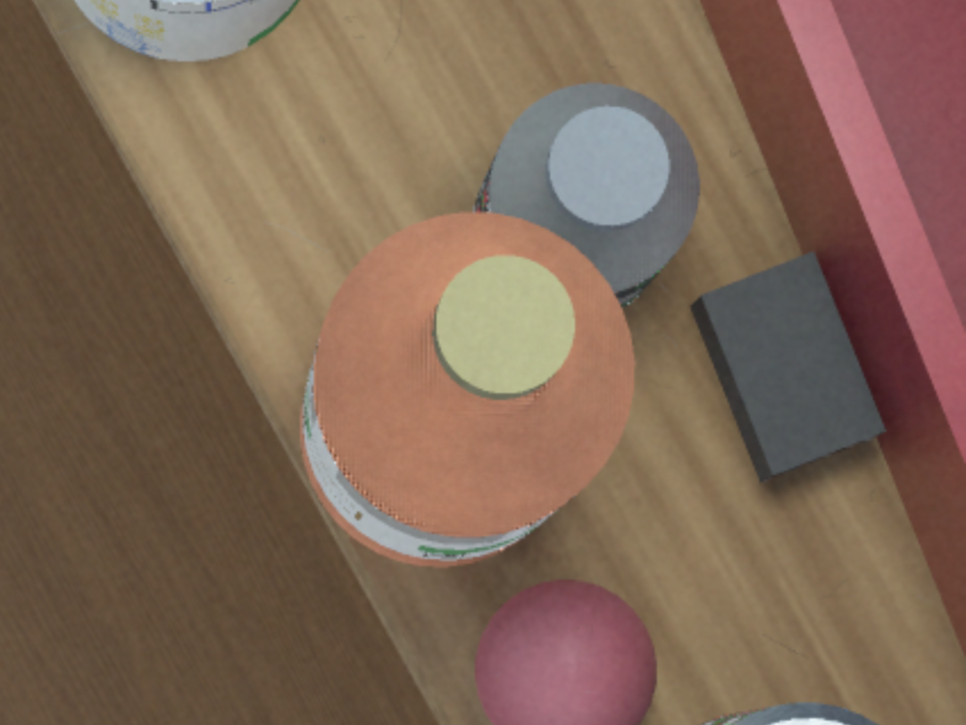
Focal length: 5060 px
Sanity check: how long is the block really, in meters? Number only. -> 0.052
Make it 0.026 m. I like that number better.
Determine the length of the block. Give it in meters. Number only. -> 0.052
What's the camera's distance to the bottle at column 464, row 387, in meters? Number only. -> 1.102
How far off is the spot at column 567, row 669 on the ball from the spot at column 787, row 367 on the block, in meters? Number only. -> 0.104
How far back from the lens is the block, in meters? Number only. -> 1.361
